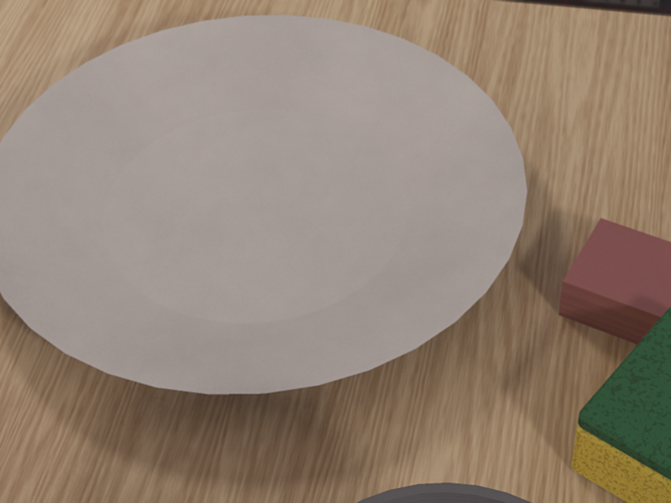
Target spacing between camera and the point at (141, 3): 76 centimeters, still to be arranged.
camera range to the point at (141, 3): 65 centimeters
